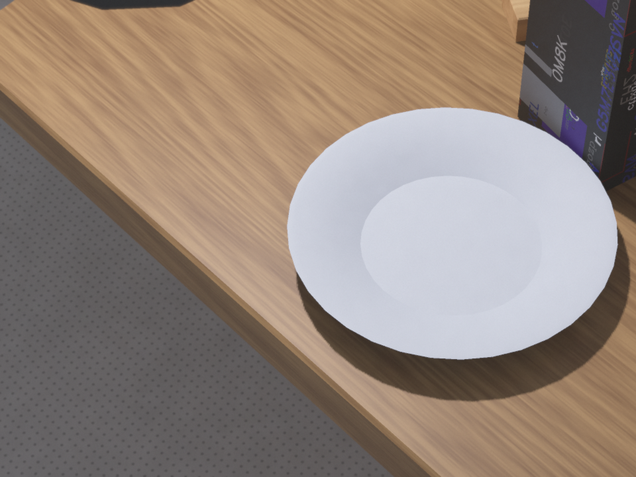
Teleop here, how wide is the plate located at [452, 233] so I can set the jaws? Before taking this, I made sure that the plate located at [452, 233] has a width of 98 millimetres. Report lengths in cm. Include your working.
Physical size = 9.8 cm (from the question)
So the width is 9.8 cm.
